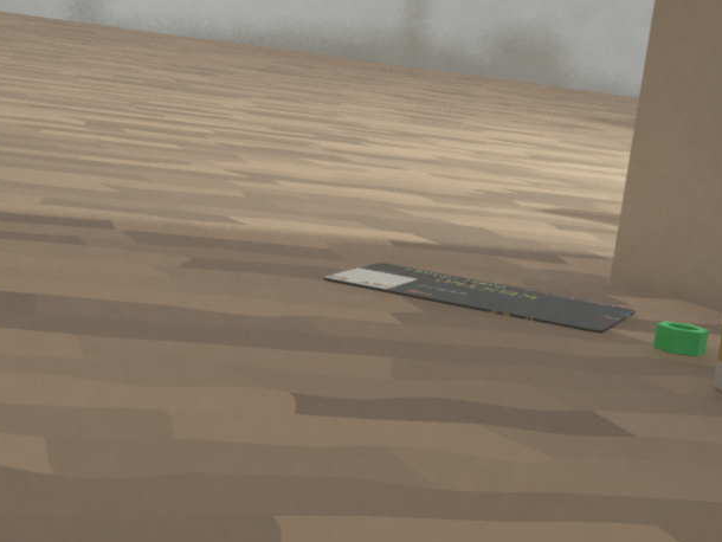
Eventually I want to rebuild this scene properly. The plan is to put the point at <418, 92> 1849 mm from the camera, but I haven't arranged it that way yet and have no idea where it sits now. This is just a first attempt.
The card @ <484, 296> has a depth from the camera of 517 mm.
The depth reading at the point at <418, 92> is 2173 mm.
